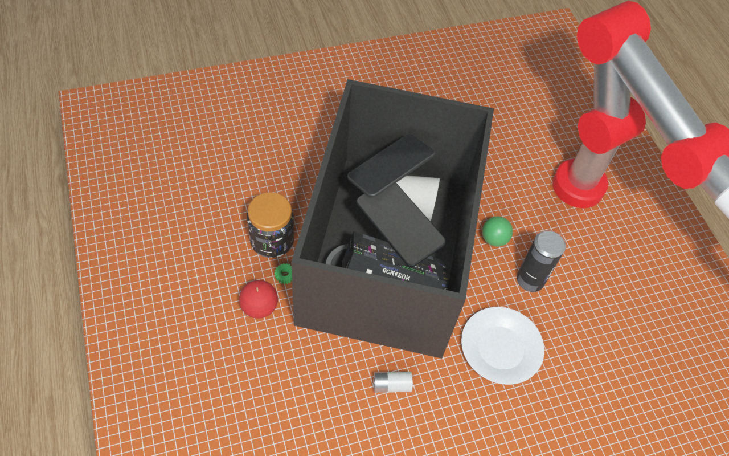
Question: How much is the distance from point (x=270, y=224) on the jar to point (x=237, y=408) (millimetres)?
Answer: 307

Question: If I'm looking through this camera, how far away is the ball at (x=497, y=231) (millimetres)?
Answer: 1318

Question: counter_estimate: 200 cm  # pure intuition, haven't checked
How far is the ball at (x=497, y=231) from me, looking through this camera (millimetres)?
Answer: 1318

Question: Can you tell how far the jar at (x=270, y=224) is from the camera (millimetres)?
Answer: 1233

